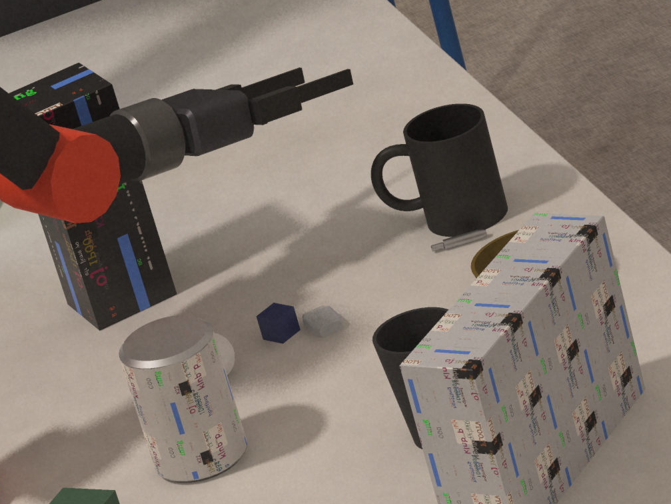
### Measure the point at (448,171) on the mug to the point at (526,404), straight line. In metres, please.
I get 0.46 m.

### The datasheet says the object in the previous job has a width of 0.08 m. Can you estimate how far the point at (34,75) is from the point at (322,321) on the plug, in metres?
Somewhere around 0.74 m.

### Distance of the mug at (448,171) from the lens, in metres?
The depth is 2.7 m.

